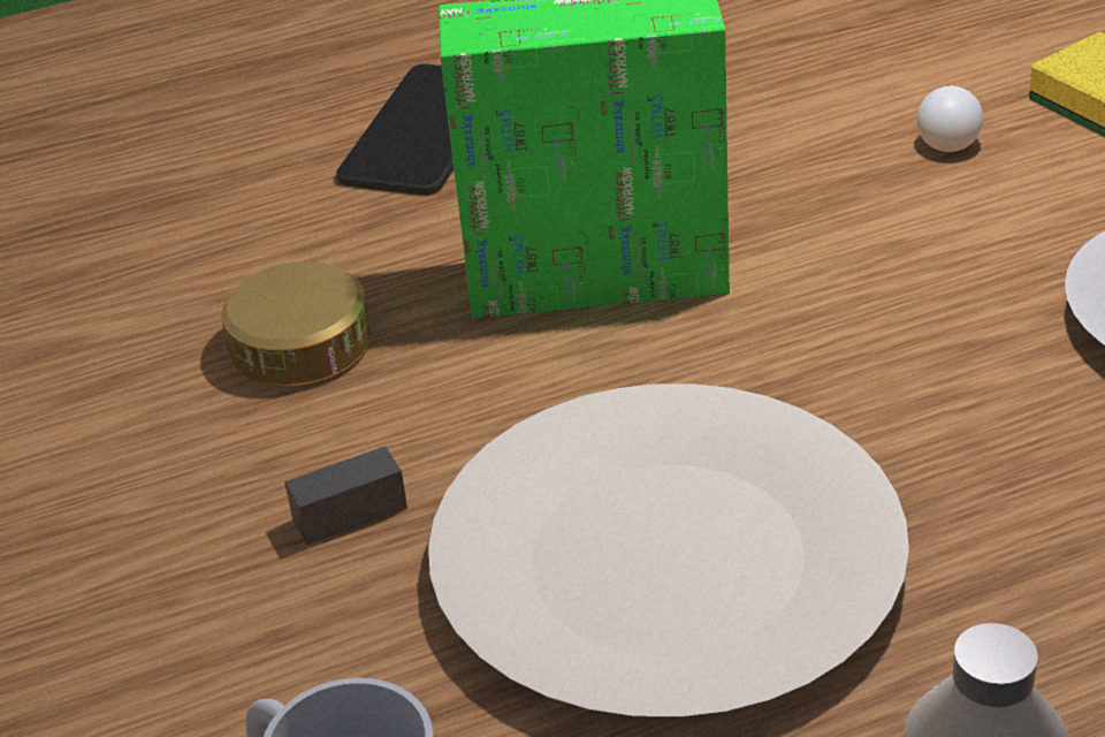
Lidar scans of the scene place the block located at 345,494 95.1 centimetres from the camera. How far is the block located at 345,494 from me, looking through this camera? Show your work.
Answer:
Depth = 95.1 cm (given)
Answer: 95.1 cm
